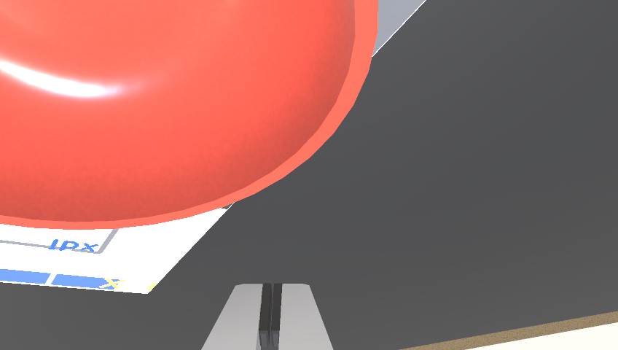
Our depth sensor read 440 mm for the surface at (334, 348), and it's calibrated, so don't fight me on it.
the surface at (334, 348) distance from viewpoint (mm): 440
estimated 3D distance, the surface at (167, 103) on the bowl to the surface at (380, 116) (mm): 86
